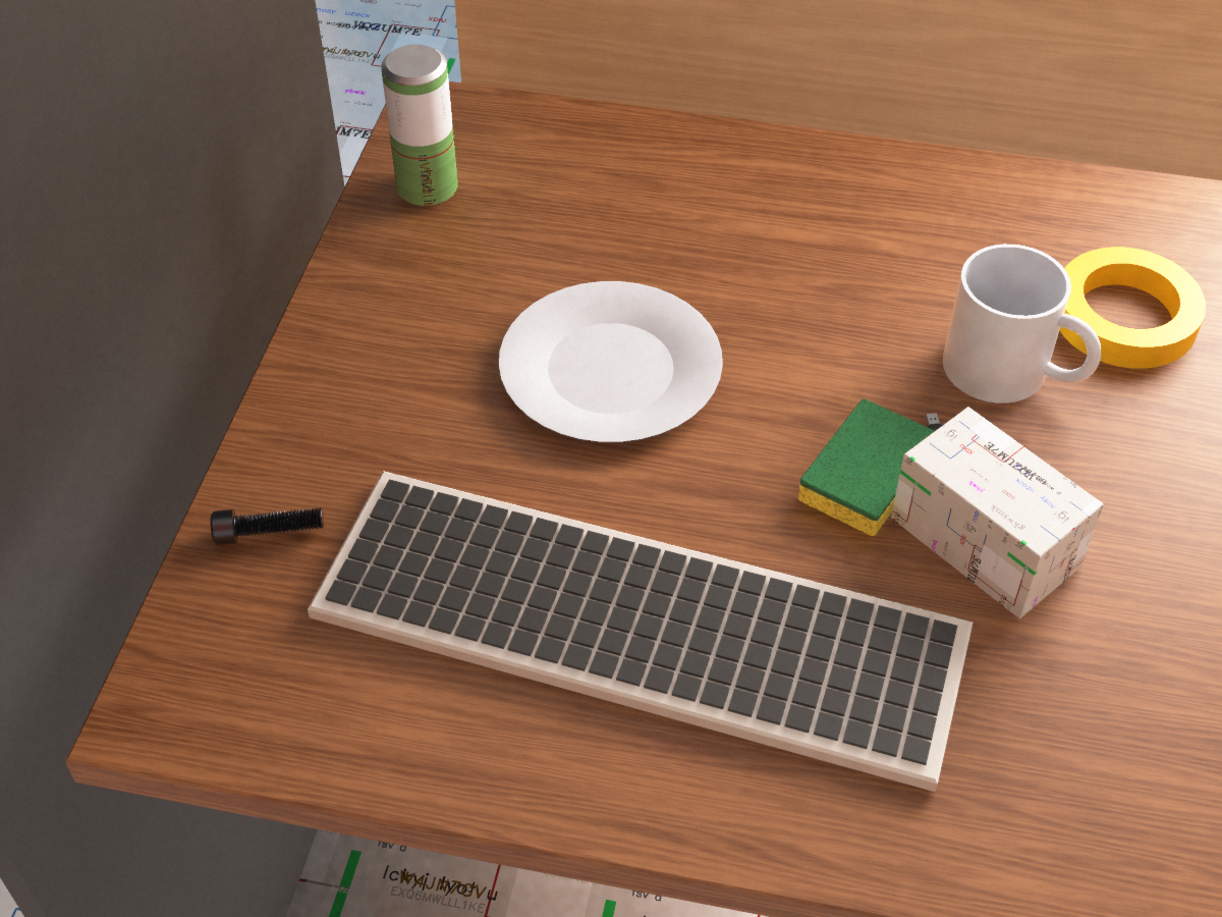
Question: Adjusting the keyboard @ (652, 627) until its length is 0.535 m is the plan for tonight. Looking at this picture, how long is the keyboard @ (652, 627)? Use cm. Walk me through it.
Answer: Distance from the camera: about 110.3 cm
Opposite edges: (346, 538), (953, 707)
Size in pixels = sqrt((953 - 346)^2 + (707 - 538)^2) = 630 px
Focal length: about 1630 px
True size = distance from the camera * size in pixels / focal length = 110.3 * 630 / 1630 = 42.6 cm
